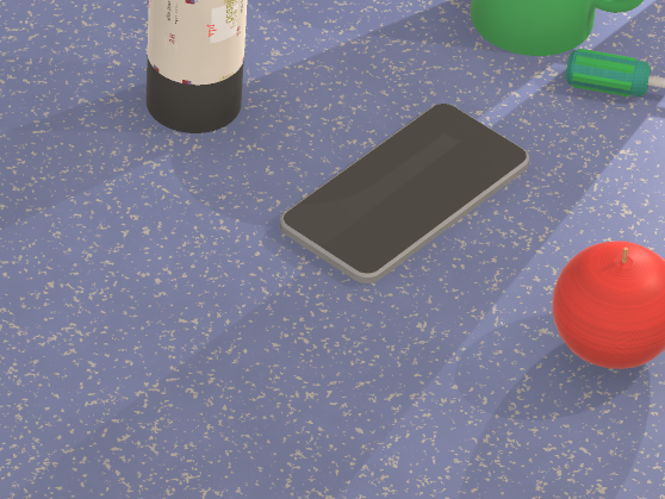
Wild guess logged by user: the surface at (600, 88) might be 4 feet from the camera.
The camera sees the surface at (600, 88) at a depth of 8 feet.
